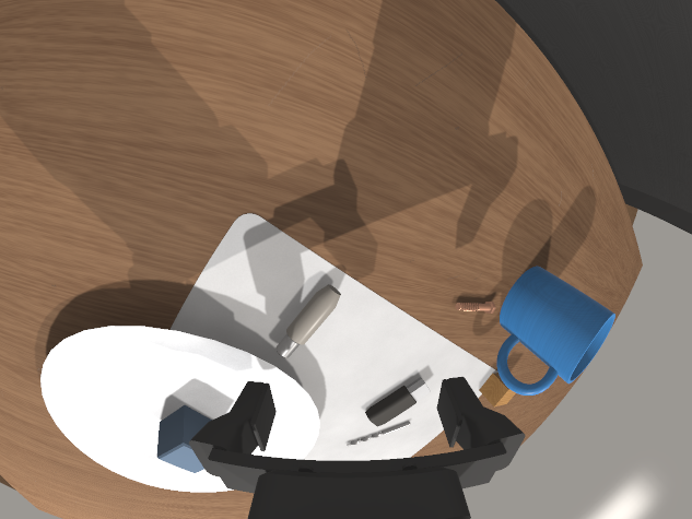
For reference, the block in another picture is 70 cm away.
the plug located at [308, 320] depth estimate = 13.9 cm
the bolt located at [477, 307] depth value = 19.4 cm
